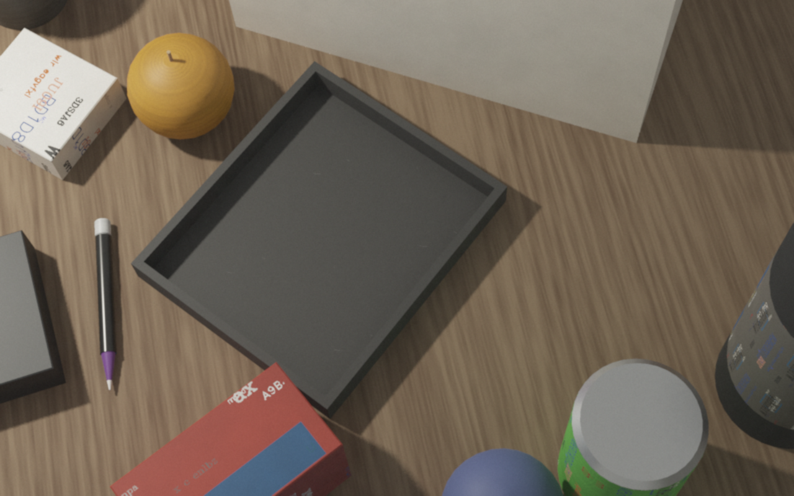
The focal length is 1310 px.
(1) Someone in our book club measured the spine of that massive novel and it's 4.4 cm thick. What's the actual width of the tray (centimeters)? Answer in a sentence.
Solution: The width of the tray is 16.7 cm.
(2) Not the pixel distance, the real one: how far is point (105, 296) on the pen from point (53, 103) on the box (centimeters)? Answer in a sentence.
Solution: The straight-line distance between point (105, 296) on the pen and point (53, 103) on the box is 14.4 cm.
